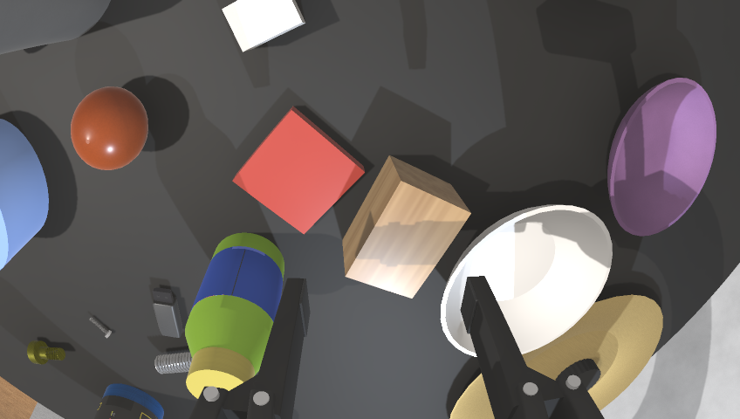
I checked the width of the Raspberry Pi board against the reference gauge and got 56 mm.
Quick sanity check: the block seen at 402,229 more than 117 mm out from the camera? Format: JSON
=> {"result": true}
